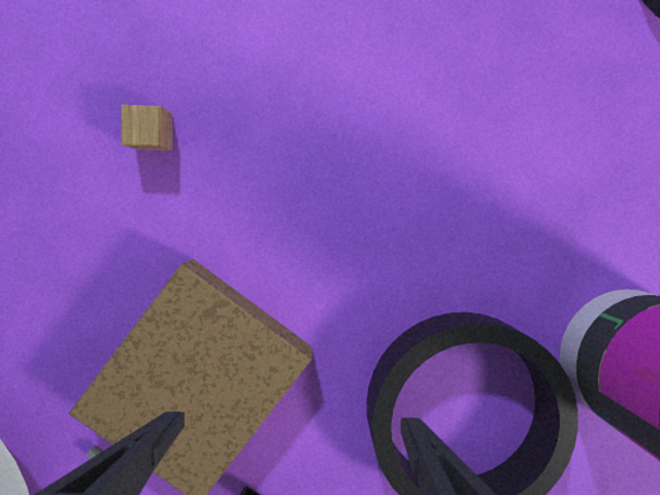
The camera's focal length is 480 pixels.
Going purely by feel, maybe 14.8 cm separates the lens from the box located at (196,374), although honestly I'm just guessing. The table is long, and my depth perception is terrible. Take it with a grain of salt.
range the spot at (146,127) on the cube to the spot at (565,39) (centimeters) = 19.5
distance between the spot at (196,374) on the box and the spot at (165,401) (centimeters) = 1.8
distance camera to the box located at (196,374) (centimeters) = 20.8
